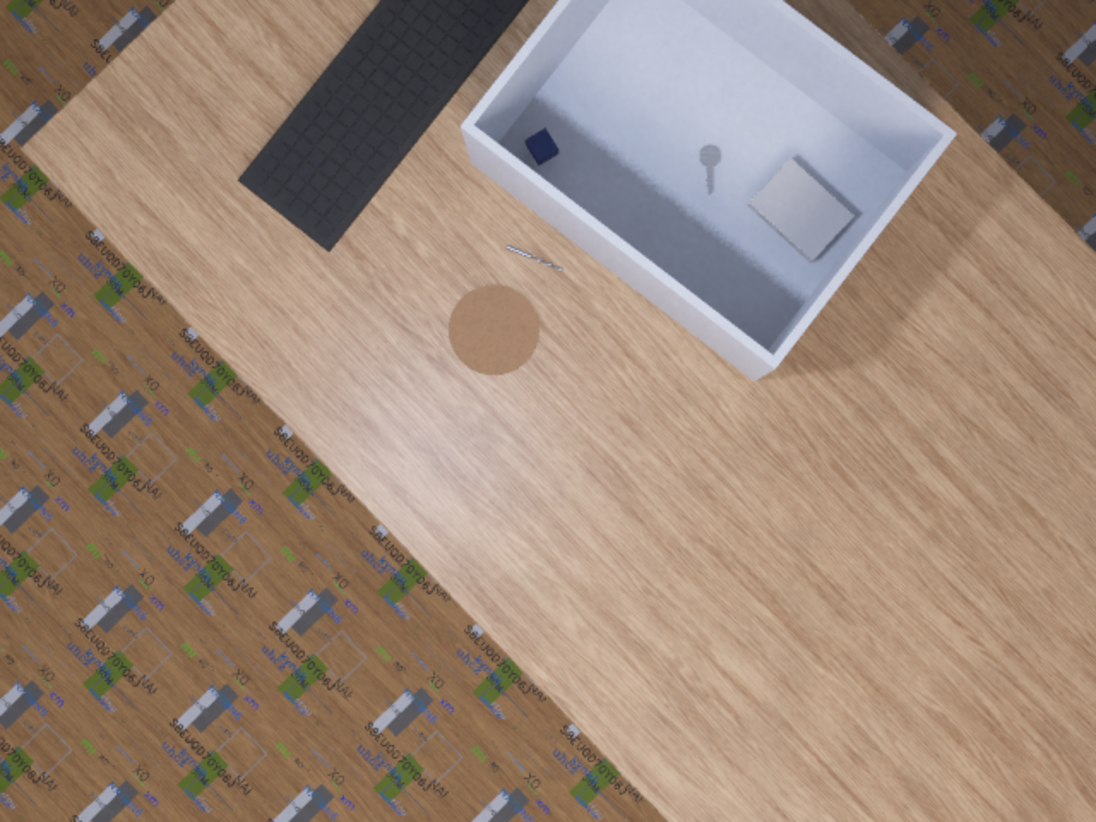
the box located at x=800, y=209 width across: 9cm
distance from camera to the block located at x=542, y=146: 212cm
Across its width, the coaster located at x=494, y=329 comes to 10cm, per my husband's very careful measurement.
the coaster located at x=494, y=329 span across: 10cm
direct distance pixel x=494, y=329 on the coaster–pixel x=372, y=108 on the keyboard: 28cm
